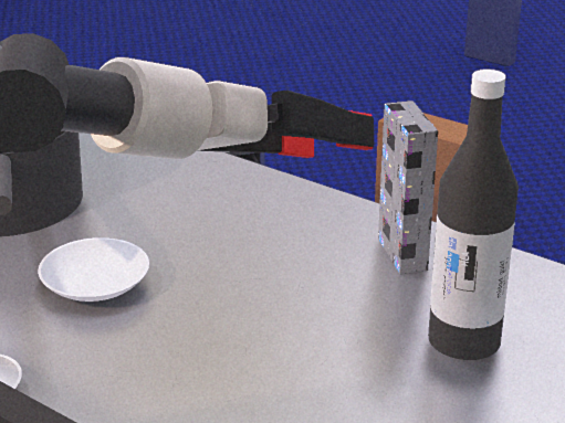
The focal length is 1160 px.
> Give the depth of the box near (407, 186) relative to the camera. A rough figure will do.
Approximately 51 in.
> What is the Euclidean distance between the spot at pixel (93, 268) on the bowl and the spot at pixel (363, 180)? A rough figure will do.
About 77 in, straight-line.
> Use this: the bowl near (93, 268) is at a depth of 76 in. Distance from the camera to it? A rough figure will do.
Depth: 76 in.
